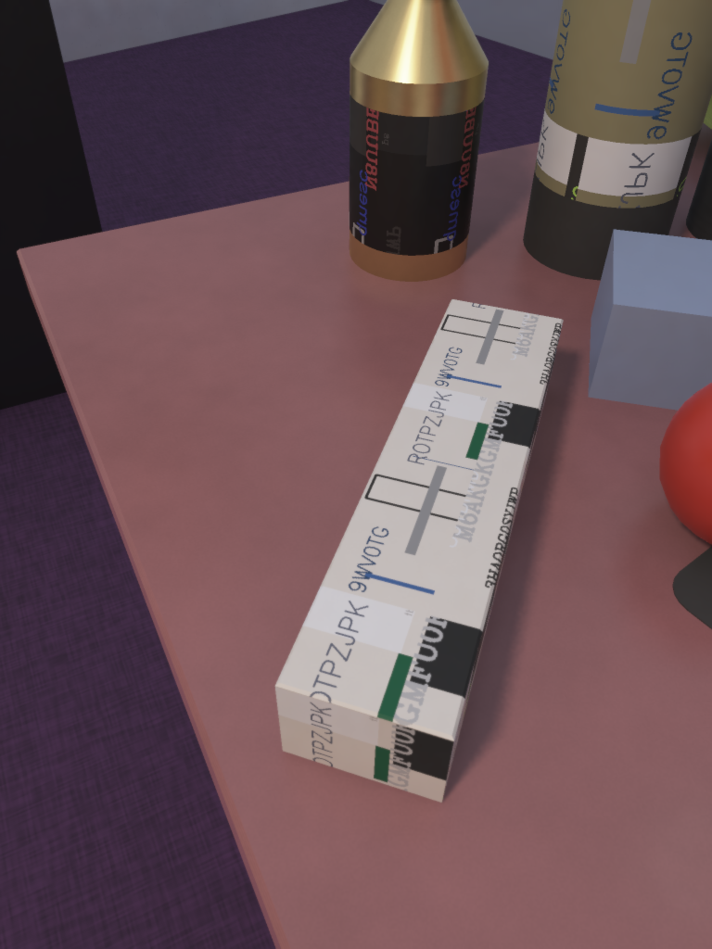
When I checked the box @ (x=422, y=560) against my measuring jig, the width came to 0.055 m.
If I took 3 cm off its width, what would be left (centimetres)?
2.5 cm
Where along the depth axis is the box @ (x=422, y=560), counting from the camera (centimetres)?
about 27.1 cm
